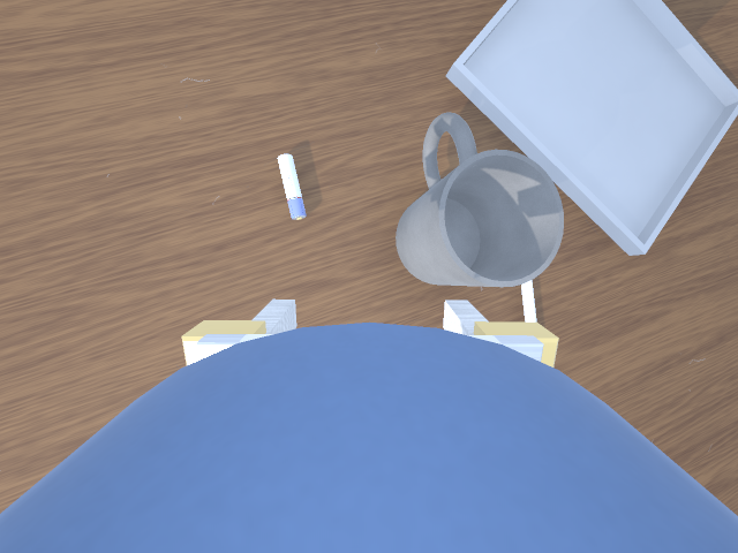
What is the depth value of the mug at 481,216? around 22 cm
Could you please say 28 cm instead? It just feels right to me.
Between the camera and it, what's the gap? around 22 cm
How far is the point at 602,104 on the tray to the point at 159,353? around 40 cm
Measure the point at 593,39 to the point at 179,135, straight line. around 35 cm
